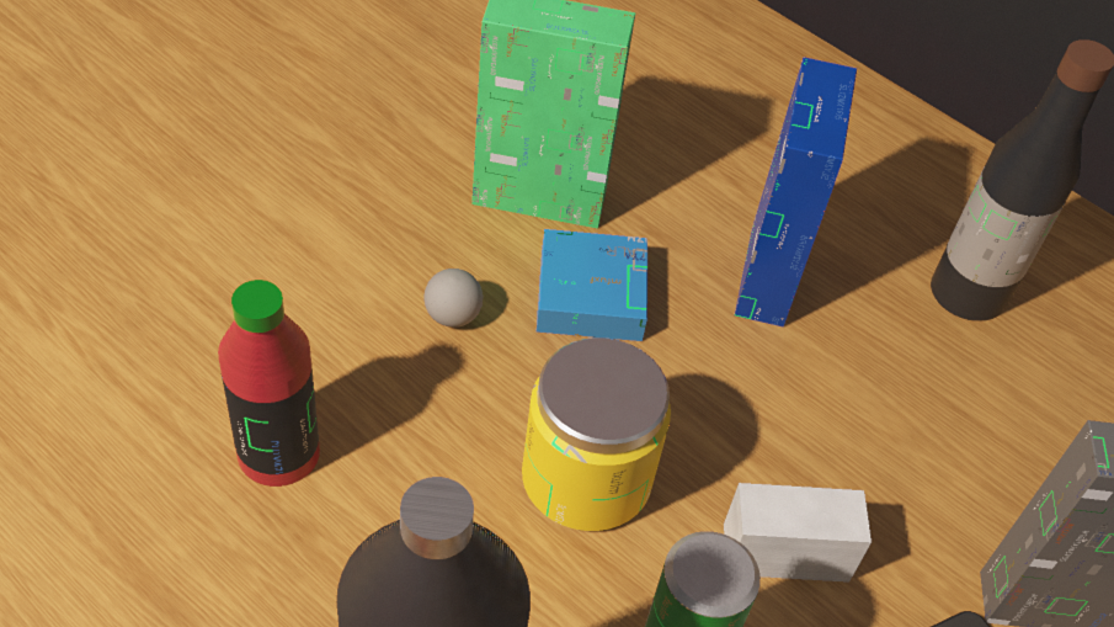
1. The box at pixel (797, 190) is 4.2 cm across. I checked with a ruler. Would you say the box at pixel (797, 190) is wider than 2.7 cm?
yes
